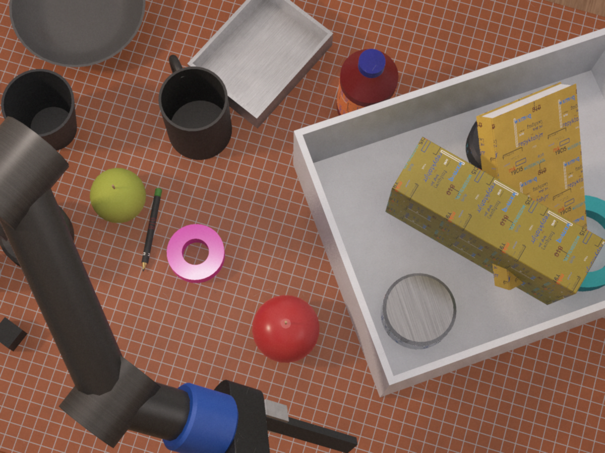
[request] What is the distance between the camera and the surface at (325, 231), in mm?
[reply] around 1243 mm
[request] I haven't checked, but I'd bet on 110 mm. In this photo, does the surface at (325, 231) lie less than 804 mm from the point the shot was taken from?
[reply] no
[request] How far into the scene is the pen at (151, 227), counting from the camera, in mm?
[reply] around 1308 mm
